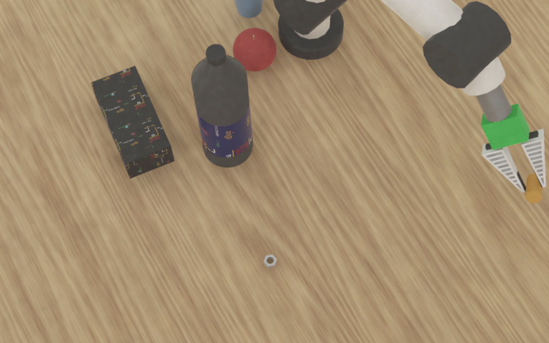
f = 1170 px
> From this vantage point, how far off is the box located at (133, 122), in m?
I'd say 2 meters.
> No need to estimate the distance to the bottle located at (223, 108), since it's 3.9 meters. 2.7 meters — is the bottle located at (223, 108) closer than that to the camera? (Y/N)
N.
